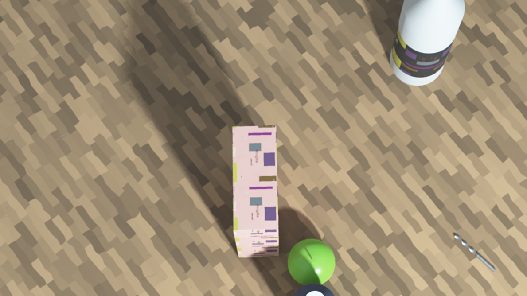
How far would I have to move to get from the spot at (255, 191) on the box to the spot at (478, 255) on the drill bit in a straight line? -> 0.4 m
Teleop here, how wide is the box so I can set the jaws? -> 0.06 m
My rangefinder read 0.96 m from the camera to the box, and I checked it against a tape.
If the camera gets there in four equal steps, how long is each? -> 0.24 m
